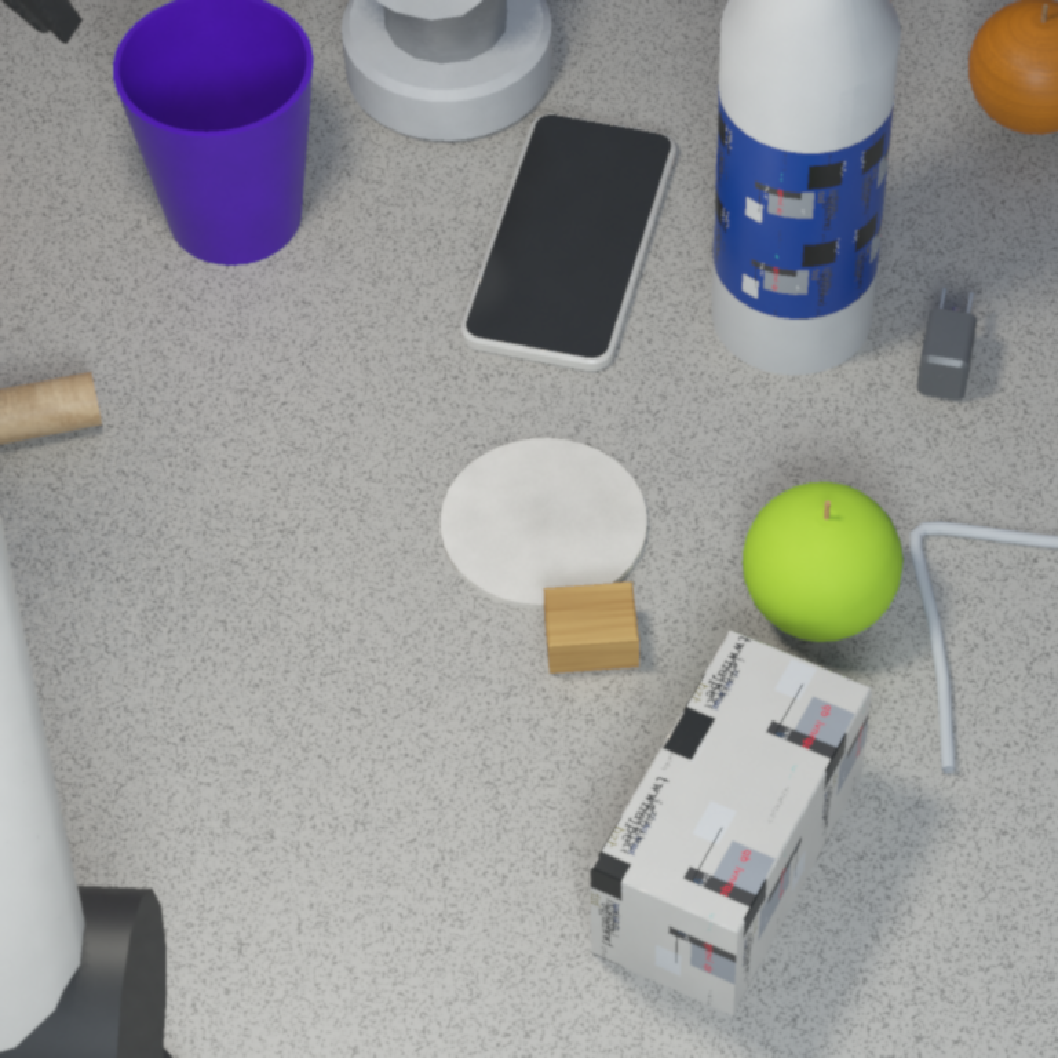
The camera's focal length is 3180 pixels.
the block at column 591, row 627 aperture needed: 0.04 metres
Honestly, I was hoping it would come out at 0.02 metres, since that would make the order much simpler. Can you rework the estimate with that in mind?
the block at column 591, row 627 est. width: 0.04 metres
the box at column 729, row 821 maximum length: 0.14 metres
